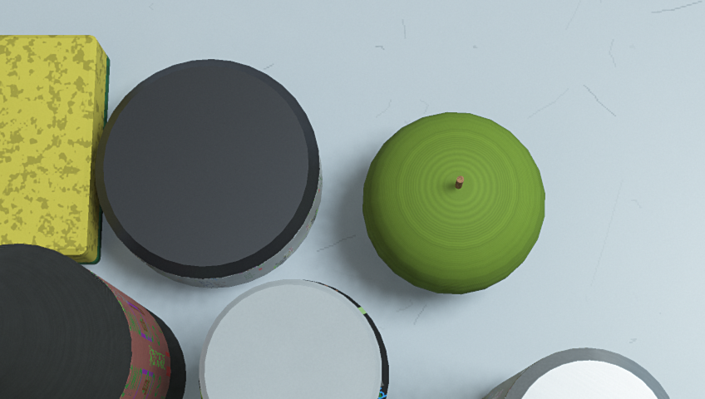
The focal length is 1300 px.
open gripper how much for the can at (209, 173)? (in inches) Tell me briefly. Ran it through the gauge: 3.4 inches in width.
Based on your figure, 3.4 inches.

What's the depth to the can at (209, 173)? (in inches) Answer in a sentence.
The depth is 18.8 inches.

